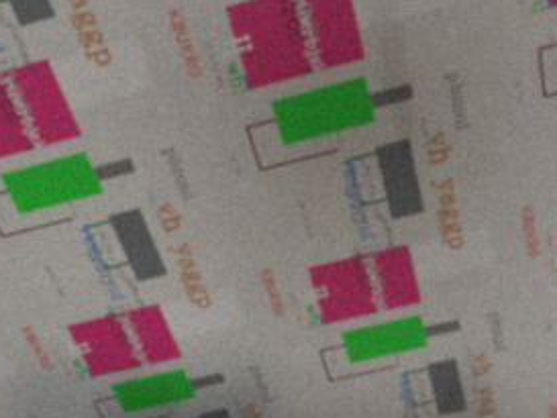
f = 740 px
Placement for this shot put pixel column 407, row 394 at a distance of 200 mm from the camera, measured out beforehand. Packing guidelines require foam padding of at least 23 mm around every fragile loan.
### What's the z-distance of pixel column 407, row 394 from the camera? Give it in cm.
20 cm

